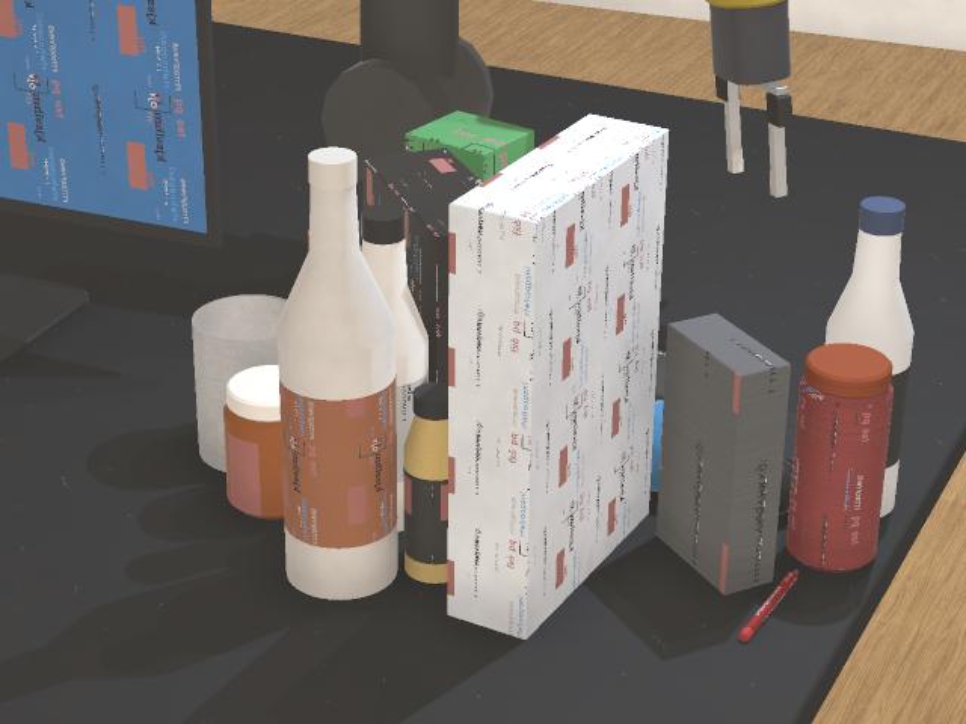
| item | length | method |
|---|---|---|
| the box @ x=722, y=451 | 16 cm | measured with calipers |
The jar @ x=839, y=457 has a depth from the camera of 123 cm.
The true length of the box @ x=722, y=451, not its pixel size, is 16 cm.
